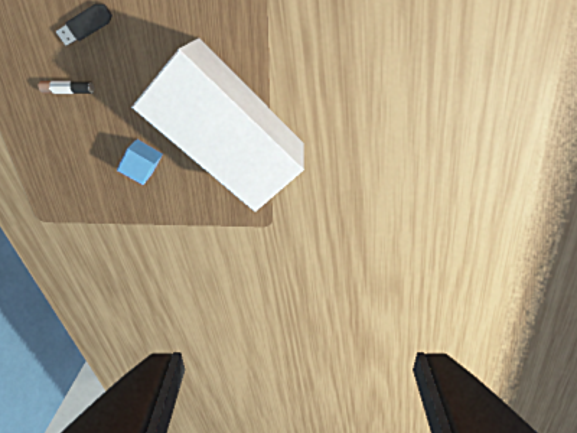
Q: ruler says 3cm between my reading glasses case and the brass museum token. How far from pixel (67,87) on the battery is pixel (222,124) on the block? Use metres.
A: 0.154 metres.
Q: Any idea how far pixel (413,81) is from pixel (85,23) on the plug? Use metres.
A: 0.277 metres.
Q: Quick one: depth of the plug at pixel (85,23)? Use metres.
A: 0.306 metres.
